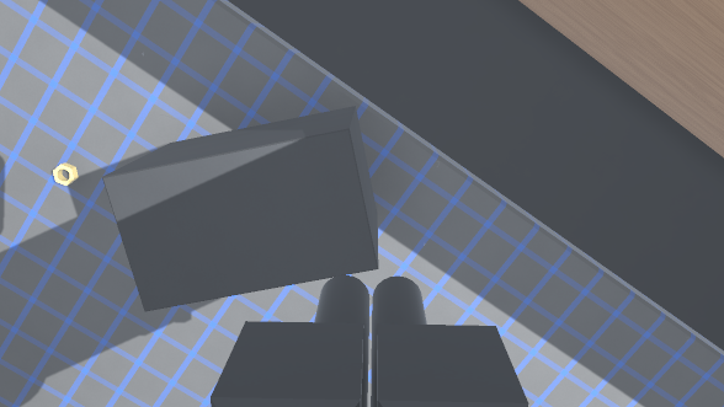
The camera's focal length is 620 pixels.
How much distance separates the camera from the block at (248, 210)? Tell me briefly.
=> 0.236 m or so.
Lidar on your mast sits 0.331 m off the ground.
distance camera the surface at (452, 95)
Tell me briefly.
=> Approximately 1.094 m.
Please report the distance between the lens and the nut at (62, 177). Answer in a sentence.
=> The camera is 0.316 m from the nut at (62, 177).
